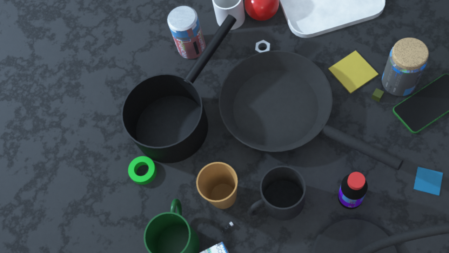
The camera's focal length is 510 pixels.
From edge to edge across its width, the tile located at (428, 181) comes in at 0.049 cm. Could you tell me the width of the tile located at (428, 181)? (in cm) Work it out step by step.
0.049 cm can't be right, so I'll go by the picture.
Depth: about 101.0 cm
Opposite edges: (415, 178), (440, 184)
Apparent size = sqrt((440 - 415)^2 + (184 - 178)^2) = 26 px
Real size = depth * apparent size / focal length = 101.0 * 26 / 510 = 5.1 cm
